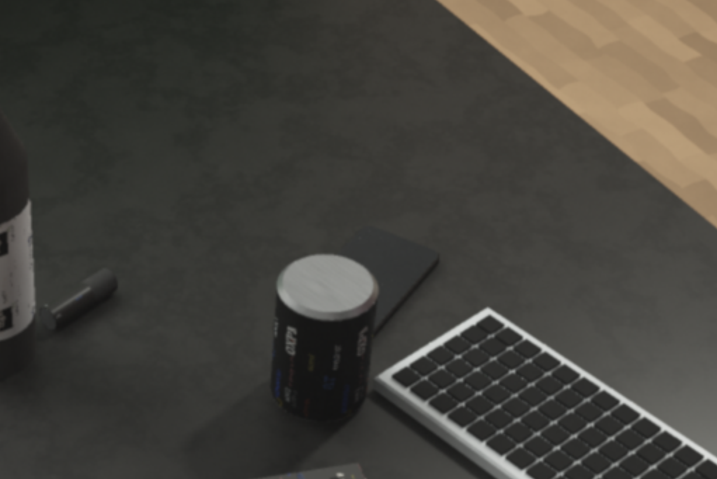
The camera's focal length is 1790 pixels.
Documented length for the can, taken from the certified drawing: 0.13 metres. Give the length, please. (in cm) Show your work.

True size ≈ 13.0 cm (from the question)
So the length is 13.0 cm.
